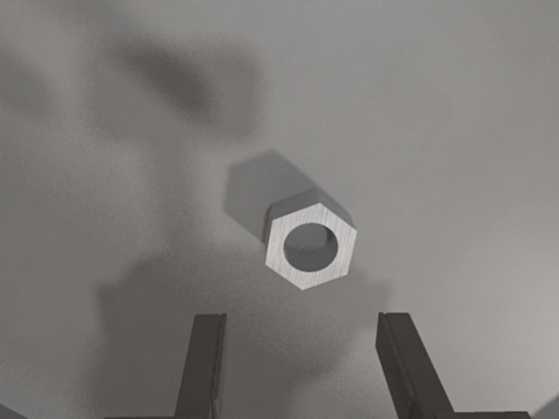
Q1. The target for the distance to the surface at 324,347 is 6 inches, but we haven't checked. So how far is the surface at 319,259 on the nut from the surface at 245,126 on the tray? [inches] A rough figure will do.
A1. 2 inches

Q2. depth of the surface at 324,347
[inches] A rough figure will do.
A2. 7 inches

